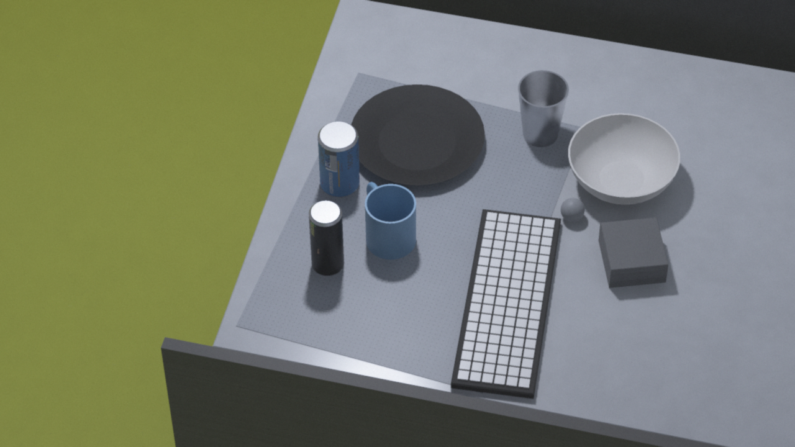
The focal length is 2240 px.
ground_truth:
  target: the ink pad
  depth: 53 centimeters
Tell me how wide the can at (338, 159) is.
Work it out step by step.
Distance from the camera: about 366.0 cm
Edges: (319, 160), (358, 158)
Size in the image = sqrt((358 - 319)^2 + (160 - 158)^2) = 39 px
Real size = distance from the camera * size in the image / focal length = 366.0 * 39 / 2240 = 6.4 cm
